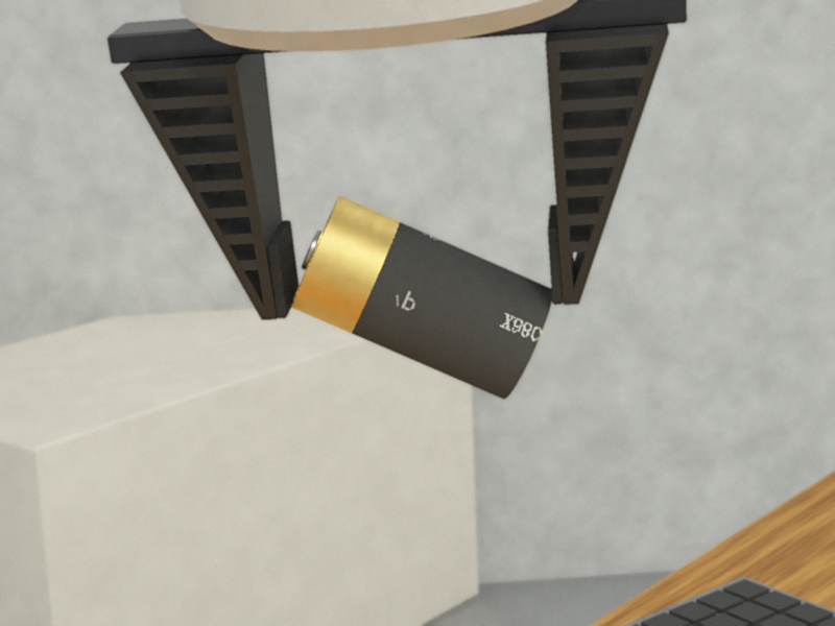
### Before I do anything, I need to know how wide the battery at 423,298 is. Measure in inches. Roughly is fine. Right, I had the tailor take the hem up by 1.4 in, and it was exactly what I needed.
1

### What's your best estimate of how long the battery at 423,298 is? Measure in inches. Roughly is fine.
2

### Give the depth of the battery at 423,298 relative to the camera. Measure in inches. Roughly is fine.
13

